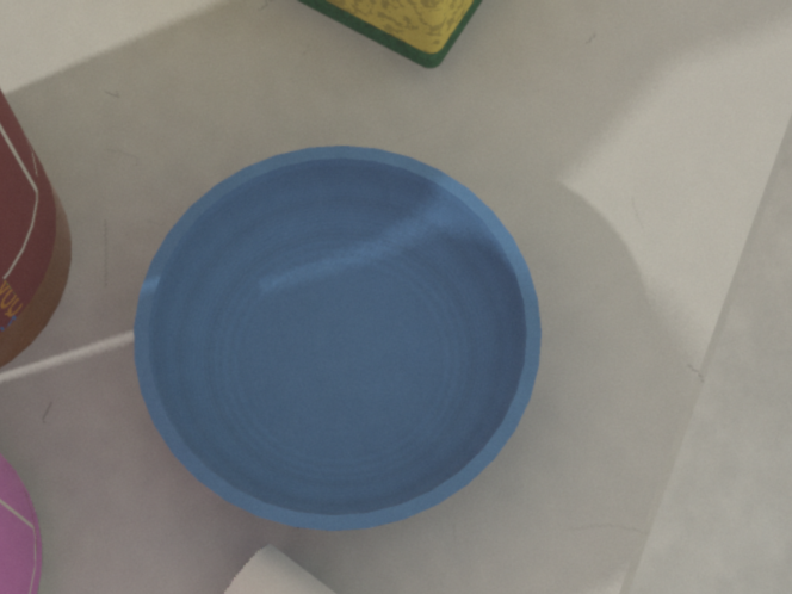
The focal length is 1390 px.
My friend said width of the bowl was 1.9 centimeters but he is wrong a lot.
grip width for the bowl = 8.3 centimeters
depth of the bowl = 30.2 centimeters
